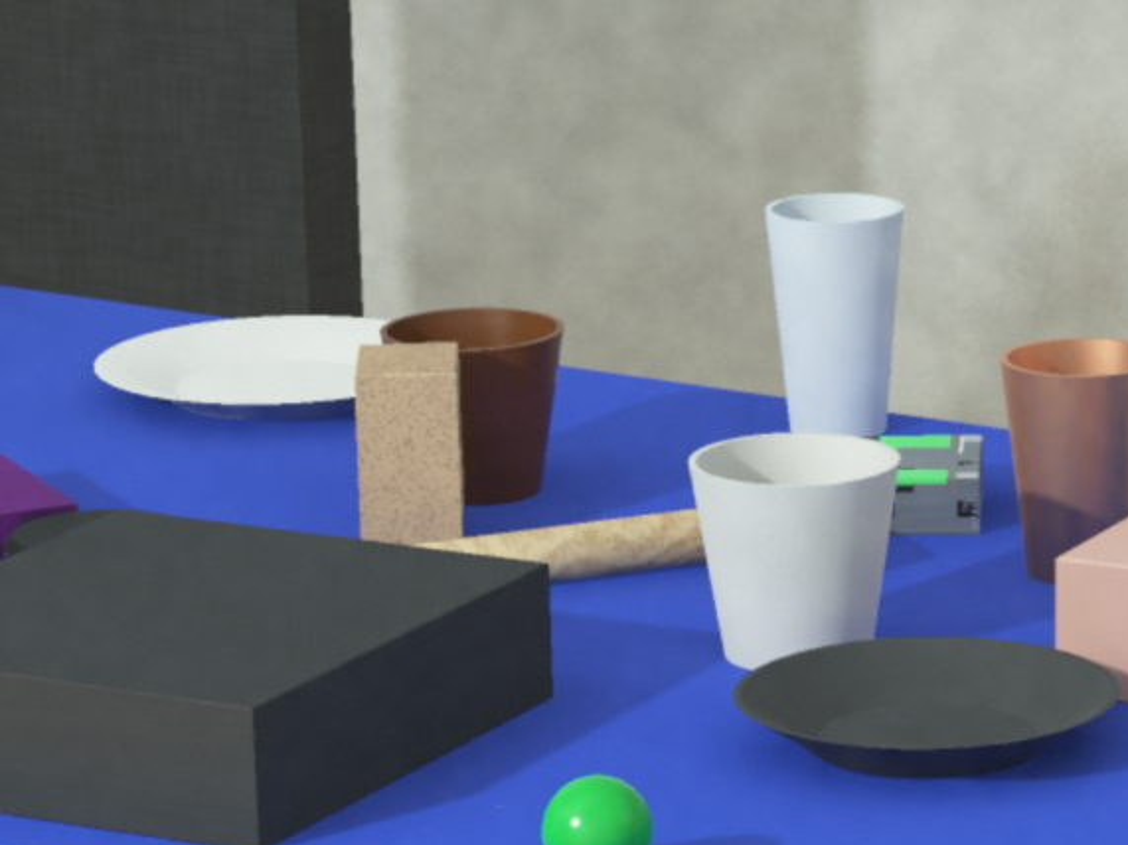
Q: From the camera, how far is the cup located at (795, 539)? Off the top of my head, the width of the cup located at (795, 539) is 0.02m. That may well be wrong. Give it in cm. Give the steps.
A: Physical span ≈ 7.9 cm
Endpoints: (709, 560), (889, 526)
Apparent span = √((889 - 709)² + (560 - 526)²) = 183 px
Focal length ≈ 6210 px
Depth = focal length × physical span / apparent span = 6210 × 7.9 / 183 = 268.1 cm
